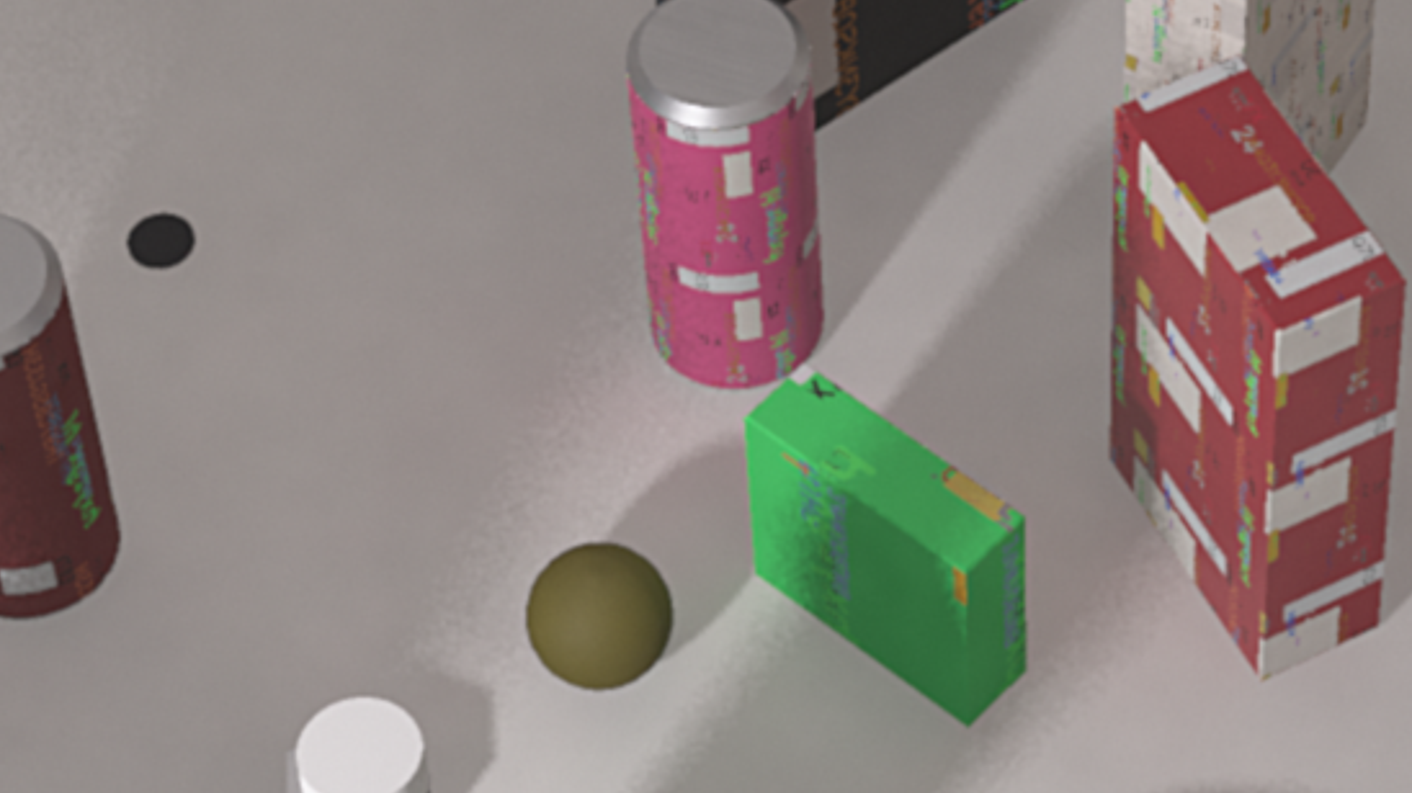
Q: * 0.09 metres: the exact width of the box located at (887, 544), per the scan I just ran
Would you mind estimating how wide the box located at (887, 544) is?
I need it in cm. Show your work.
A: Physical size ≈ 9.0 cm (as stated)
No estimate is needed, so the answer is 9.0 cm.
